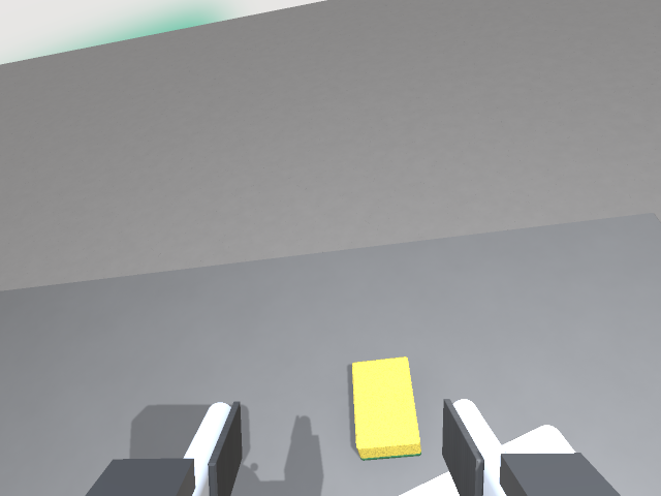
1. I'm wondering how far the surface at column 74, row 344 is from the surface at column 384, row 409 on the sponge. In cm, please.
51
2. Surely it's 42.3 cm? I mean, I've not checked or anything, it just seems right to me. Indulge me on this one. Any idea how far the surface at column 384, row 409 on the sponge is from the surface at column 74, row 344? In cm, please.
51
